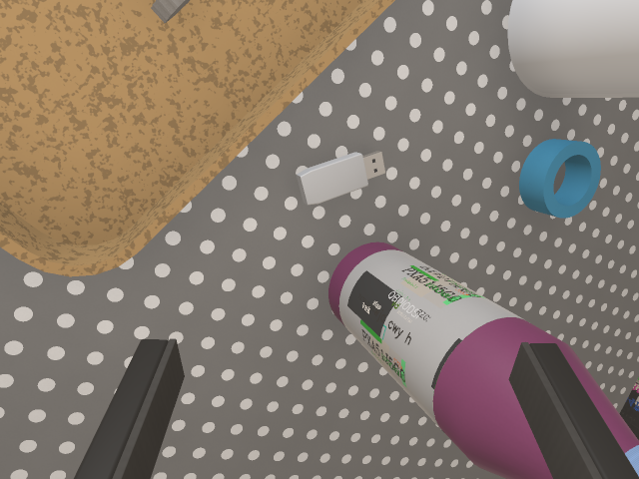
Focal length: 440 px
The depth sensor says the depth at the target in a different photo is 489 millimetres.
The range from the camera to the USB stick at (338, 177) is 224 millimetres.
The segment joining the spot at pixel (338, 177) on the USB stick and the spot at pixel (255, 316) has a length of 87 millimetres.
